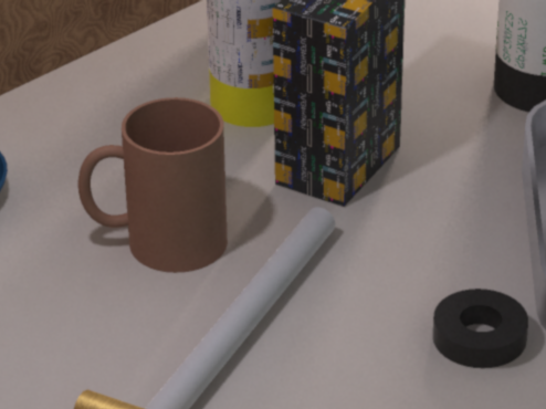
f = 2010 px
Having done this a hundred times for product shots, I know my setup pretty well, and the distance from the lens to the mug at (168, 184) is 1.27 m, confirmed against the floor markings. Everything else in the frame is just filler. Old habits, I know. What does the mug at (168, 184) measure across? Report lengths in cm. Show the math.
Depth ~ 127.0 cm (as stated)
Endpoints: (78, 188), (224, 183)
Size in the image = sqrt((224 - 78)**2 + (188 - 183)**2) = 146 px
Physical size = depth * size in the image / focal length = 127.0 * 146 / 2010 = 9.2 cm
